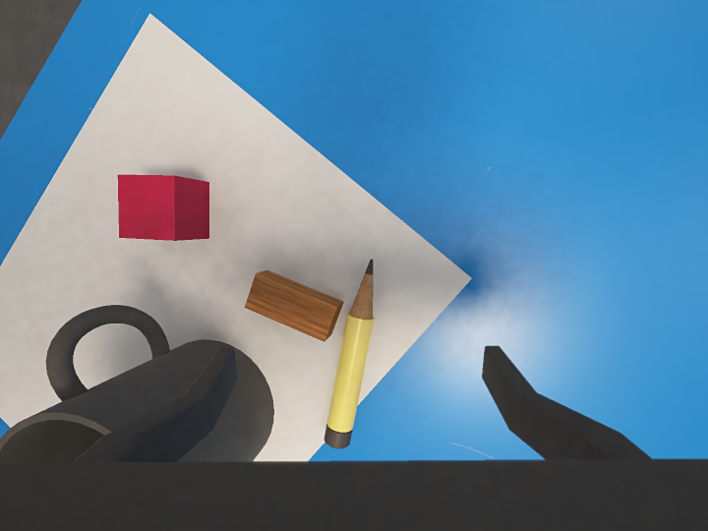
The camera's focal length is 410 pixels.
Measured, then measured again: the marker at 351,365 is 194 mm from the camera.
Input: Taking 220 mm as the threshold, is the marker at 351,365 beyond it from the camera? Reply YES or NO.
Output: NO
